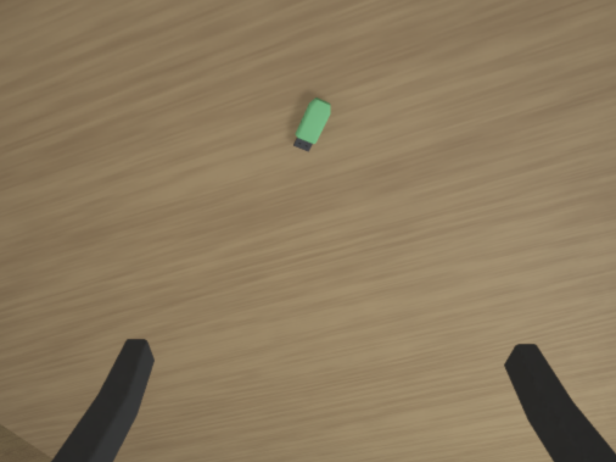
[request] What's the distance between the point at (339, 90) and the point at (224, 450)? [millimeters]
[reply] 604 mm
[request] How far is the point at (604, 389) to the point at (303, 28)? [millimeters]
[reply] 640 mm
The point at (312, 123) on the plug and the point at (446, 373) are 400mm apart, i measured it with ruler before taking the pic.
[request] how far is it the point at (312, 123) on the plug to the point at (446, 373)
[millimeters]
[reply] 400 mm
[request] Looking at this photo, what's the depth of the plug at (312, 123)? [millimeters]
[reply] 327 mm
